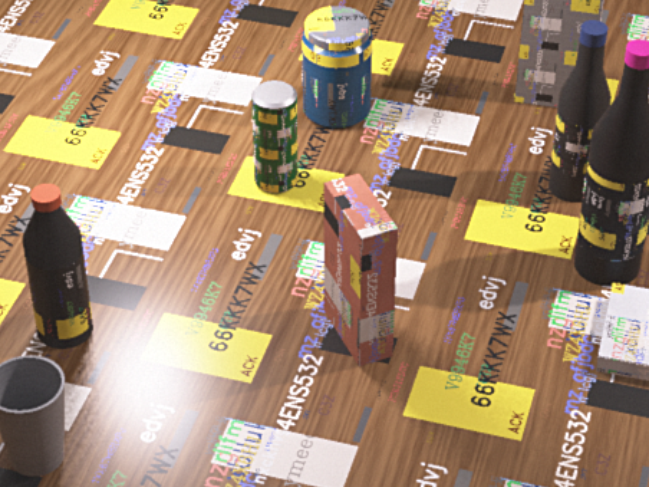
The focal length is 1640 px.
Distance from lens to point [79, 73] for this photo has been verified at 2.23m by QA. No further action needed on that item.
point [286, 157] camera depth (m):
2
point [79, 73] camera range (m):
2.23
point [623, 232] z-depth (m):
1.86
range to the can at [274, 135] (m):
1.98
